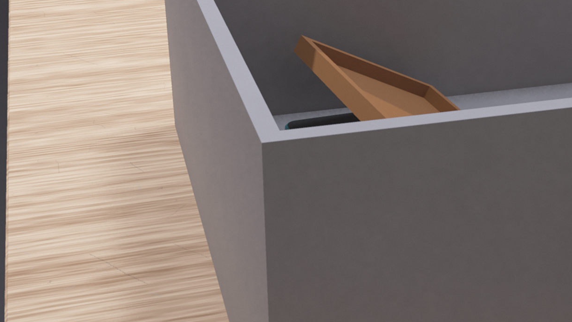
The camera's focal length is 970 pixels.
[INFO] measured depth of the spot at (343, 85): 0.651 m
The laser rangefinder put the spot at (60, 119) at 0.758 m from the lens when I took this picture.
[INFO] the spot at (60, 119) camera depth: 0.758 m
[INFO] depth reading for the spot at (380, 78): 0.717 m
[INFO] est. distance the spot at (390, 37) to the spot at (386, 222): 0.397 m
